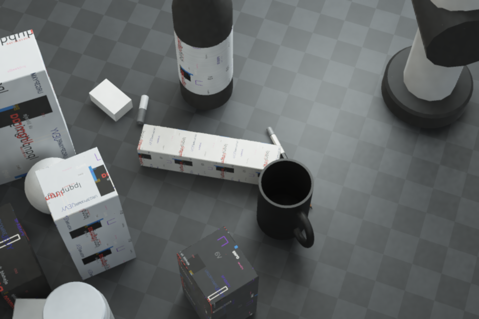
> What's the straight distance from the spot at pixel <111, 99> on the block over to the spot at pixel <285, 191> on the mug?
~0.28 metres.
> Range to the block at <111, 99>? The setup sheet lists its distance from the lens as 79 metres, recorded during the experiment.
About 1.141 metres, going by the photo. Is 79 metres a typo?
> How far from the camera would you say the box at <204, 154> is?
~1.07 metres.
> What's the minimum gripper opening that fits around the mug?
~0.067 metres.
